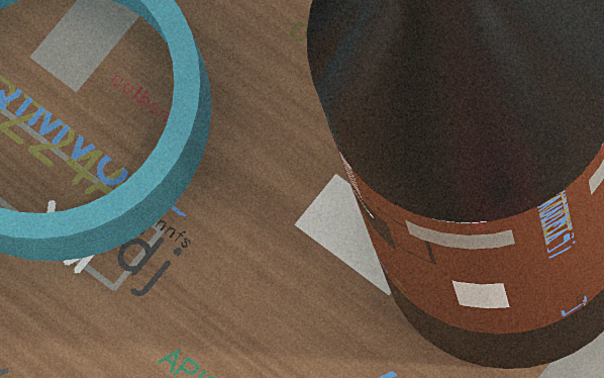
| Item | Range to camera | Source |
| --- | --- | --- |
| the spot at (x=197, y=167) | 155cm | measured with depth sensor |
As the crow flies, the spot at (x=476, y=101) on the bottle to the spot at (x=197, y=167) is 31cm.
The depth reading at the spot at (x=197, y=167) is 155cm.
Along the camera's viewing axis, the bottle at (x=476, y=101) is 126cm out.
